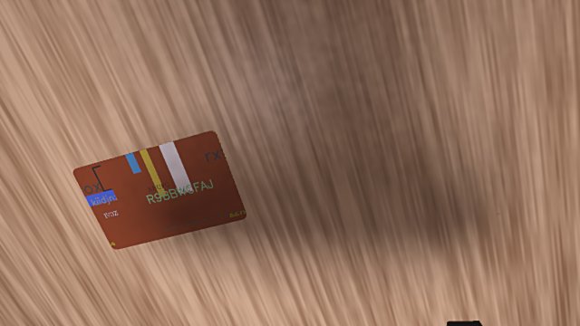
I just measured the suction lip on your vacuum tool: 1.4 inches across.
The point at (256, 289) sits 8.8 inches from the camera.
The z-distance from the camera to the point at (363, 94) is 7 inches.
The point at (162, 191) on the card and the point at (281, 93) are 3.4 inches apart.
